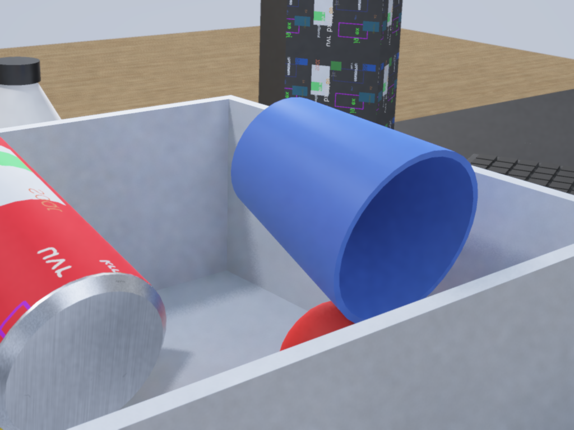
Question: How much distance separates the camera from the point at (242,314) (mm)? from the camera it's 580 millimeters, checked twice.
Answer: 580 millimeters

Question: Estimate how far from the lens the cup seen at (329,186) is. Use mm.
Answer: 392 millimeters

